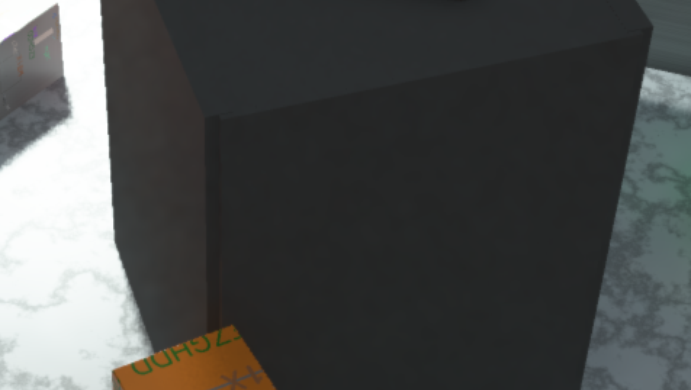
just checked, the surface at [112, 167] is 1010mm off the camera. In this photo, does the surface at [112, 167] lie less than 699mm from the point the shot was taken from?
No.
